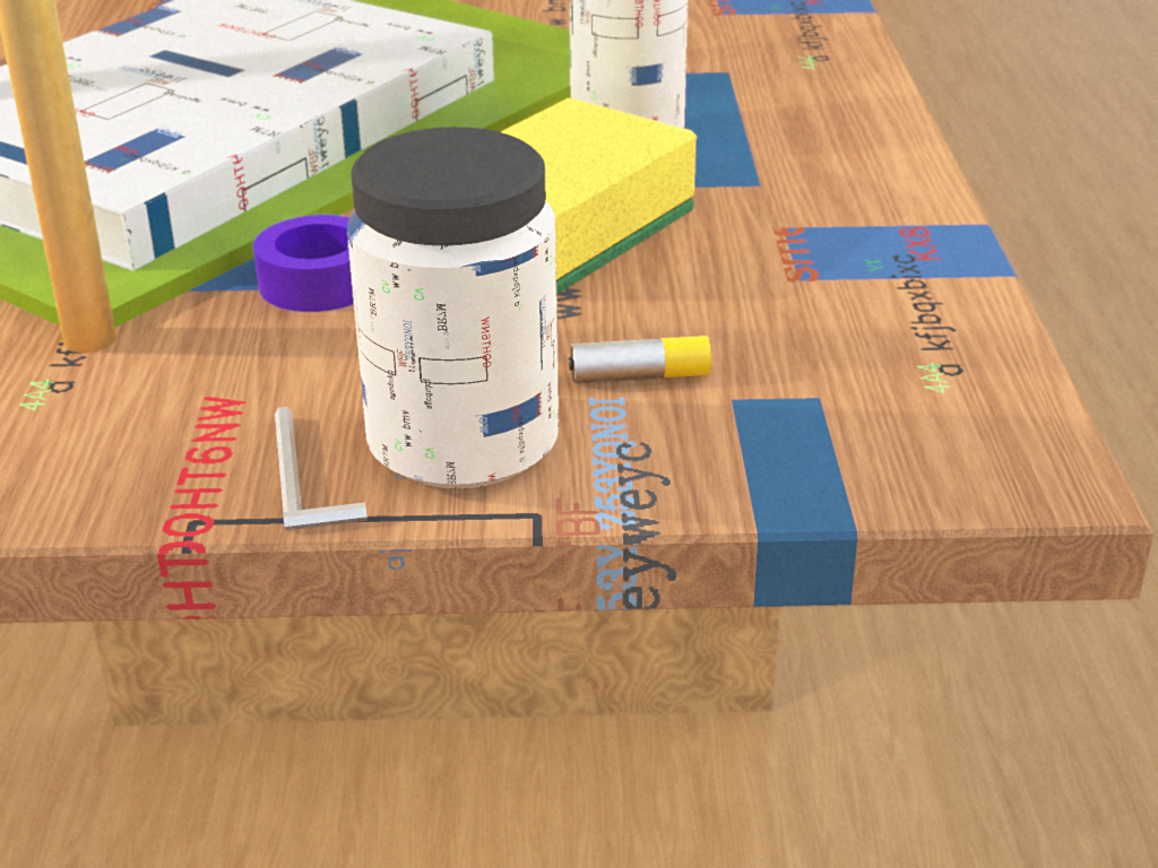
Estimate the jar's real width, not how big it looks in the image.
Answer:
About 63 millimetres
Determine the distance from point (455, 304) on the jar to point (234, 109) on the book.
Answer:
About 285 millimetres
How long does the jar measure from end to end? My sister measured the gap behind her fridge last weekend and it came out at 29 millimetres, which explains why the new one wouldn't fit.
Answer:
About 116 millimetres
